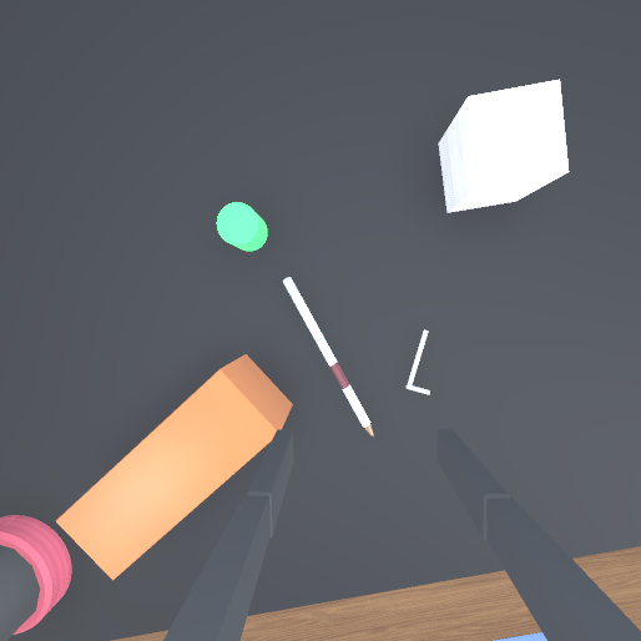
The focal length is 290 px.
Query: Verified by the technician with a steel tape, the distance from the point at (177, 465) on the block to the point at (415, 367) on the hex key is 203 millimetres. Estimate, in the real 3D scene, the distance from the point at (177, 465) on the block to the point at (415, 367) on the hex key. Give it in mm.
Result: 203 millimetres
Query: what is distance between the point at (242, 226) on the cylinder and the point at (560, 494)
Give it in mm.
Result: 363 millimetres
